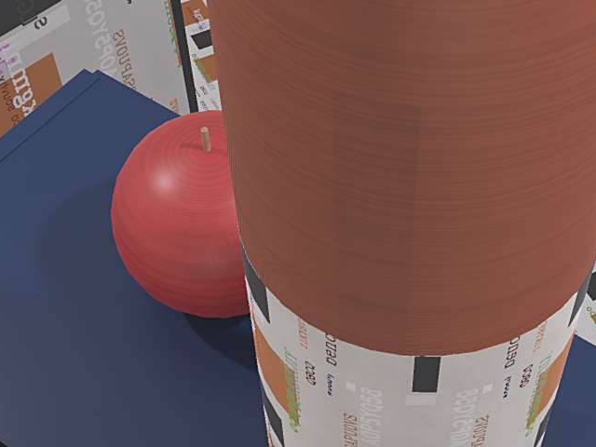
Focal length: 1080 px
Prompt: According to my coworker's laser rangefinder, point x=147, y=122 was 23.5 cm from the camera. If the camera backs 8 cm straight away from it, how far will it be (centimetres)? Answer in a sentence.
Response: Going by the figure you gave, it's 31.5 cm.

